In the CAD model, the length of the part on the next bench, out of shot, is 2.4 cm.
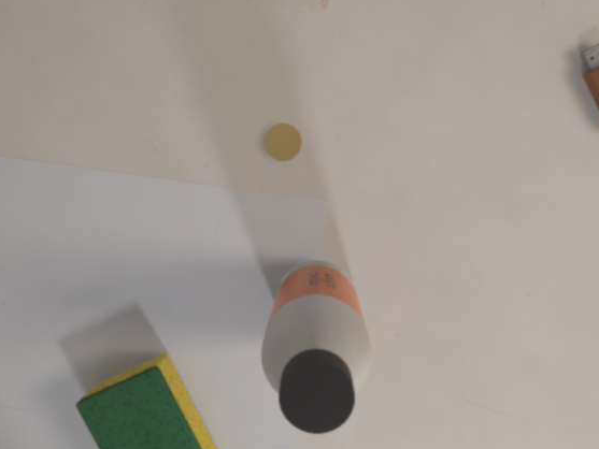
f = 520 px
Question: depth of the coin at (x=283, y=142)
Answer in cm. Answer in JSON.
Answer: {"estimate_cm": 32.8}

